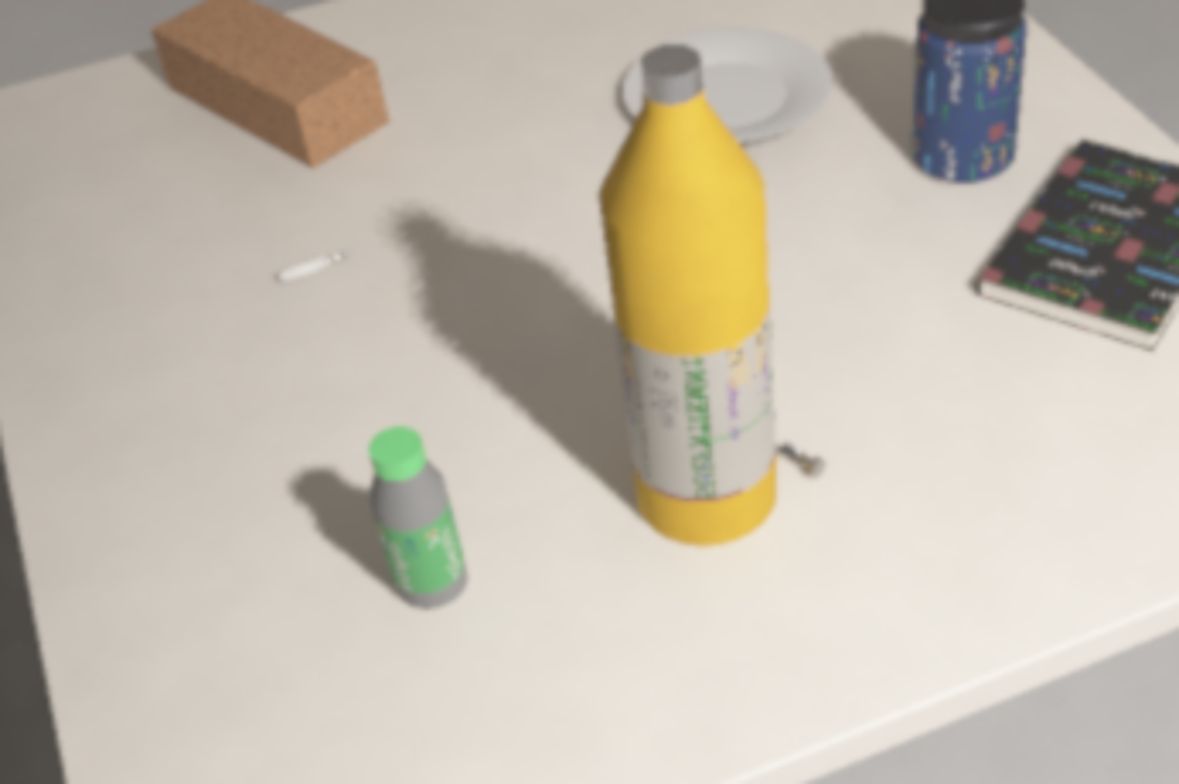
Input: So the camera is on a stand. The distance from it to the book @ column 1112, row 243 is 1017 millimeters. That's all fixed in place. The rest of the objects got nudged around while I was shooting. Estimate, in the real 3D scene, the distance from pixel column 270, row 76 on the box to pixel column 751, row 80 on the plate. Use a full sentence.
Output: The Euclidean distance from pixel column 270, row 76 on the box to pixel column 751, row 80 on the plate measures 338 millimeters.
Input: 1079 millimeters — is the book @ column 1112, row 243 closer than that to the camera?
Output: Yes.
